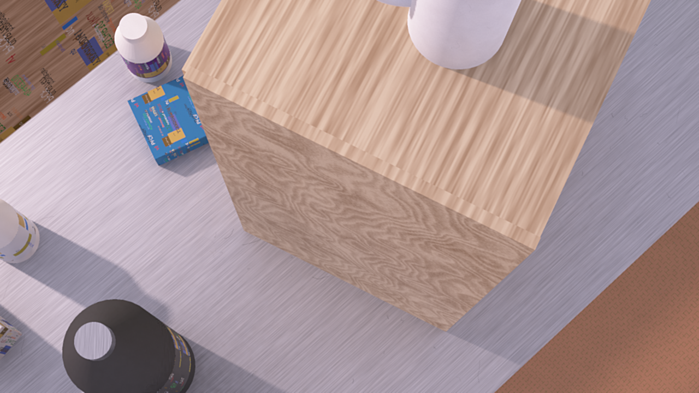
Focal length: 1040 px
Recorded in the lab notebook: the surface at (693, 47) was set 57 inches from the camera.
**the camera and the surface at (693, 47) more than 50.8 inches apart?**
yep

